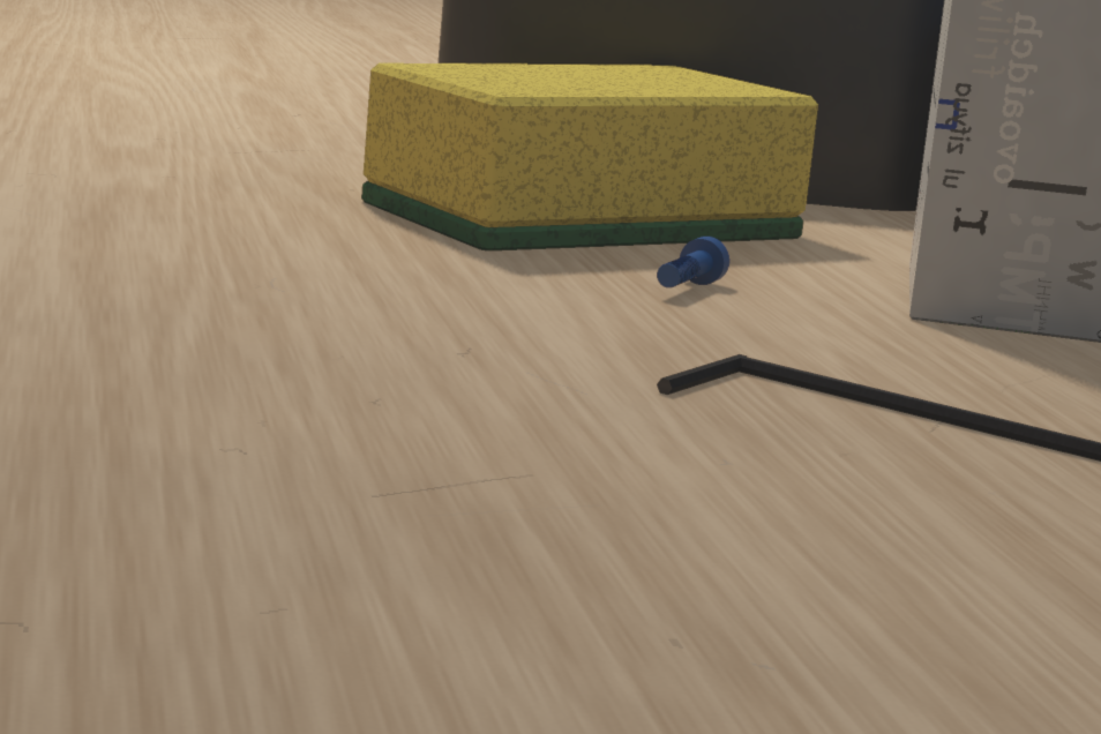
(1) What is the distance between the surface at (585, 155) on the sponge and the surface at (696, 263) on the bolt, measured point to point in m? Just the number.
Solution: 0.053
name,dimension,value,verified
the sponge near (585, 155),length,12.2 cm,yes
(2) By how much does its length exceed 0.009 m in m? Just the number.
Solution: 0.113
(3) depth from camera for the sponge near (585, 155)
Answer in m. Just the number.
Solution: 0.522
